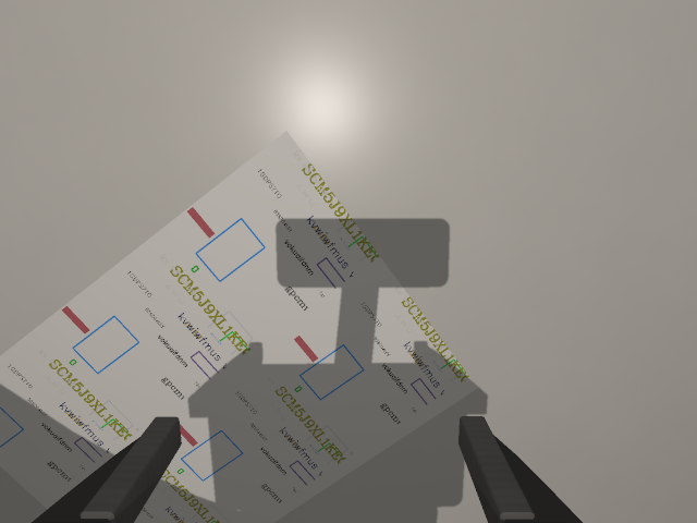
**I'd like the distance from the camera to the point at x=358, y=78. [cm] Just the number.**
25.2

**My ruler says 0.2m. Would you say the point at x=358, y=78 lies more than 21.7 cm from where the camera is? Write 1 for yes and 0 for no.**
0

